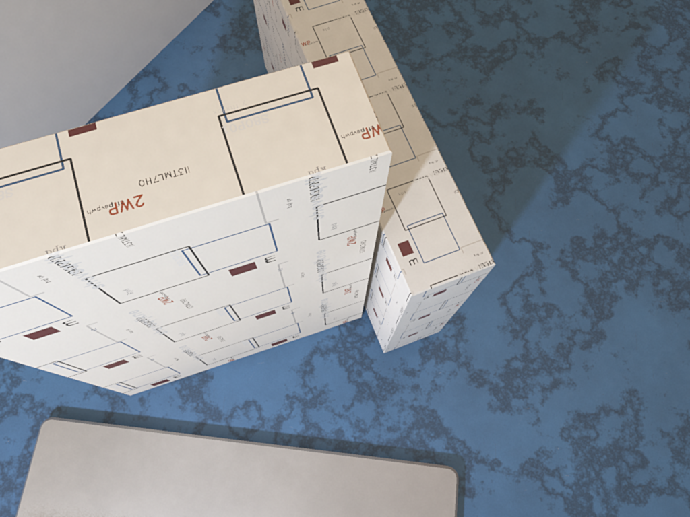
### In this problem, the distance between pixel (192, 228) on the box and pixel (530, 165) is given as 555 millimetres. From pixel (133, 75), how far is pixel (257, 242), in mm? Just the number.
535

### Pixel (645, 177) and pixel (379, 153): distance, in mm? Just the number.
576

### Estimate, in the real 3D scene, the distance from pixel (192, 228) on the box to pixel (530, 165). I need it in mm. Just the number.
555

